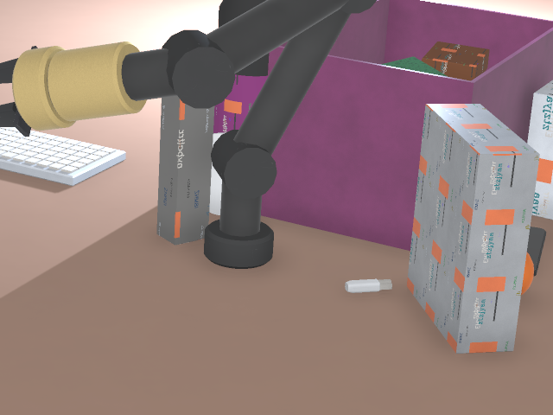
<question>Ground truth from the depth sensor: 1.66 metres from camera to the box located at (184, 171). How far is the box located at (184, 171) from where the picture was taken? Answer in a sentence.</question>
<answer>The box located at (184, 171) sits 1.66 metres from the camera.</answer>
